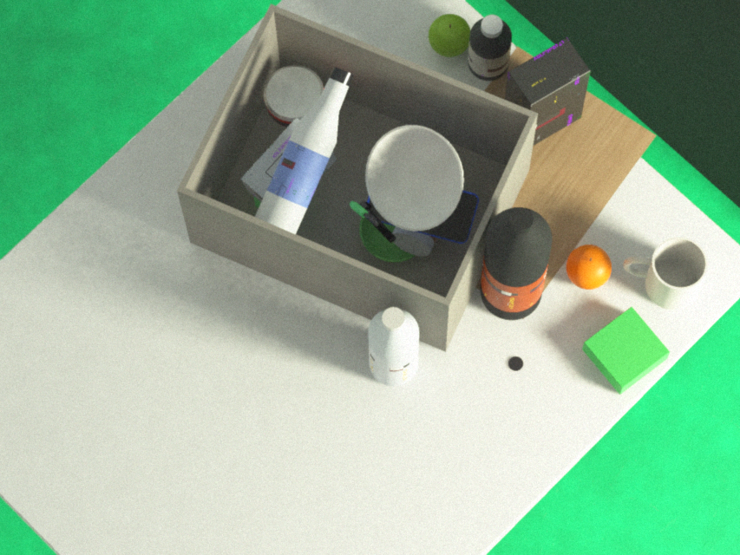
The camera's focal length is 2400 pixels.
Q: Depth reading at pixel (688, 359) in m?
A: 4.14 metres.
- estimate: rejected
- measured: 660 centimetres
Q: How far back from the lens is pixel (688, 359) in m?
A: 6.6 metres.
